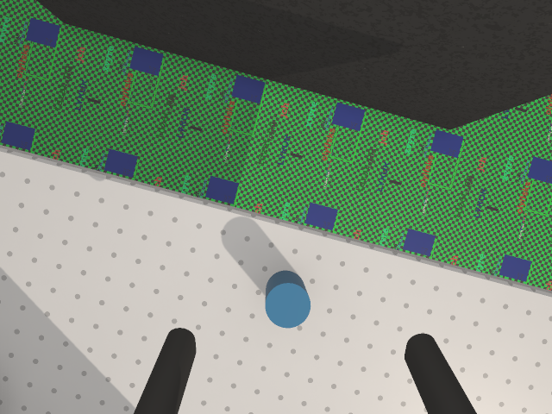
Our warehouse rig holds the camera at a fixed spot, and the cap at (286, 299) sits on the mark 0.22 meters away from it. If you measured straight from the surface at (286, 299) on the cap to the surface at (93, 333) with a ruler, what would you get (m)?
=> 0.15 meters
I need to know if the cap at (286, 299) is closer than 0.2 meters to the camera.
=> No
